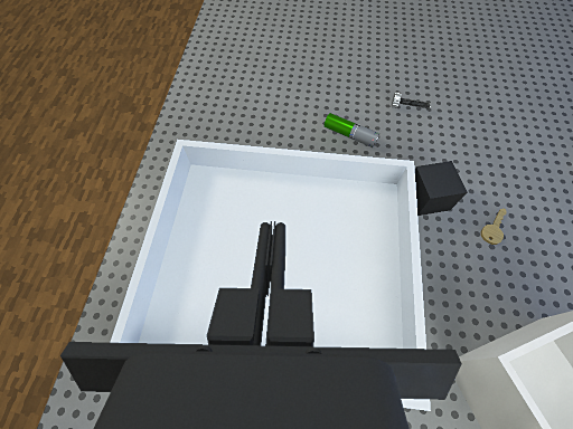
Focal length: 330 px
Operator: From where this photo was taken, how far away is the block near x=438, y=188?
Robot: About 330 millimeters.
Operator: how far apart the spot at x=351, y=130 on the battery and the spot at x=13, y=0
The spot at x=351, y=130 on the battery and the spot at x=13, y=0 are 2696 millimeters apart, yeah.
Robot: 2696 millimeters.
